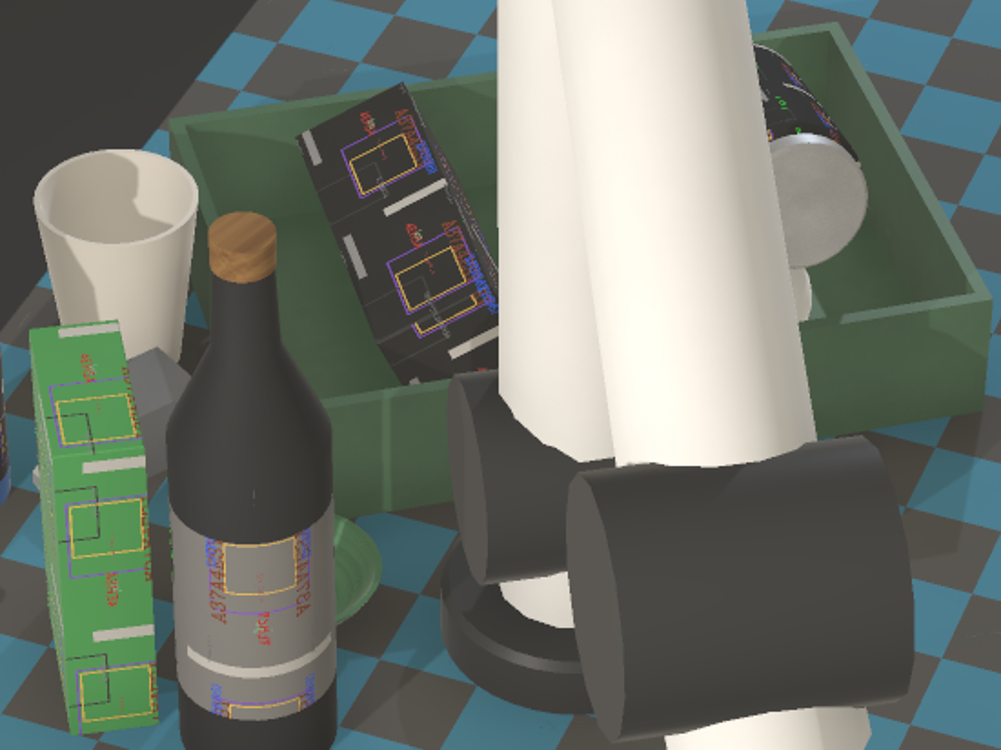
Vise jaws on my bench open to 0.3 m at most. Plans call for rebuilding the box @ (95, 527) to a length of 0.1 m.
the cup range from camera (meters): 2.5
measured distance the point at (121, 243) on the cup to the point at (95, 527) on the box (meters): 0.3
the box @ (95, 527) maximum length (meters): 0.2
